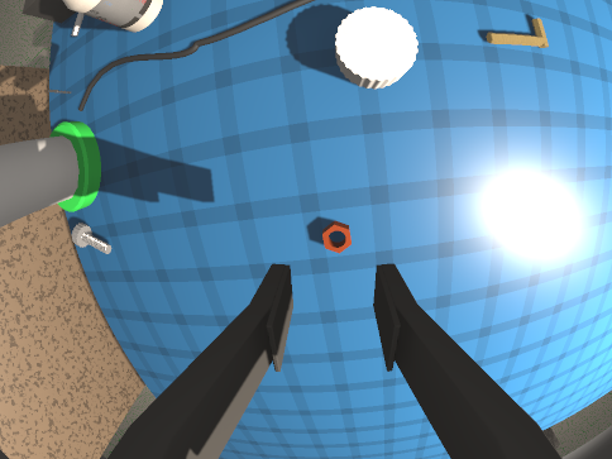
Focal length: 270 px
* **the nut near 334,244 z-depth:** 19.9 centimeters.
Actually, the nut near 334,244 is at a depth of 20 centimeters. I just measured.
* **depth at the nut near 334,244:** 20 centimeters.
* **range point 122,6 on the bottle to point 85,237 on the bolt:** 21.4 centimeters.
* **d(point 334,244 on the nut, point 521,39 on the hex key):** 22.2 centimeters.
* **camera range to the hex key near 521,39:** 12.4 centimeters.
